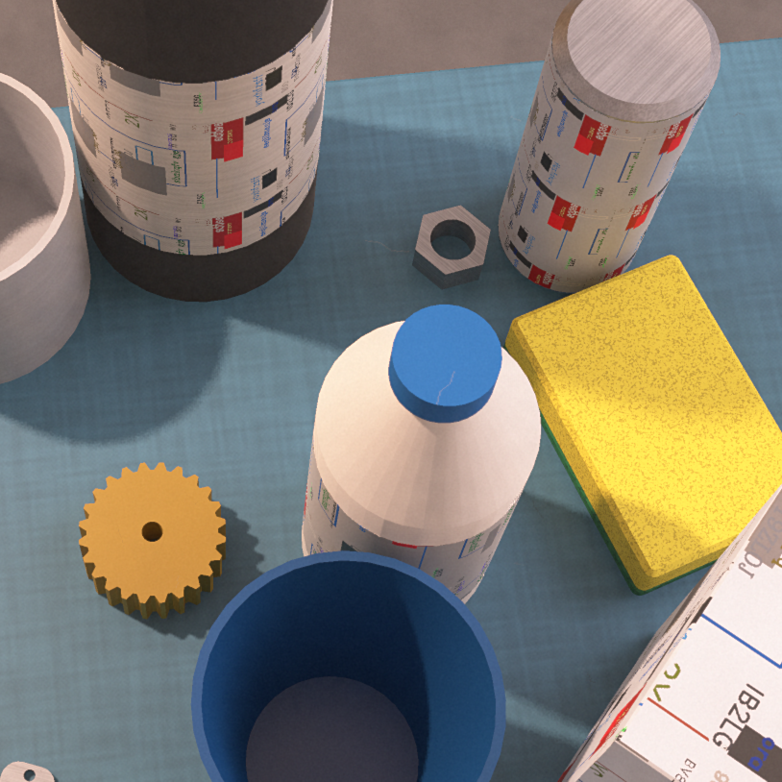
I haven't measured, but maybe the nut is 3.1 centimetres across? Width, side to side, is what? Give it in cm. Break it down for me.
Distance from the camera ~ 68.2 cm
Opposite edges: (417, 240), (484, 255)
Apparent span = sqrt((484 - 417)**2 + (255 - 240)**2) = 69 px
Focal length ~ 1840 px
True span = distance from the camera * apparent span / focal length = 68.2 * 69 / 1840 = 2.6 cm
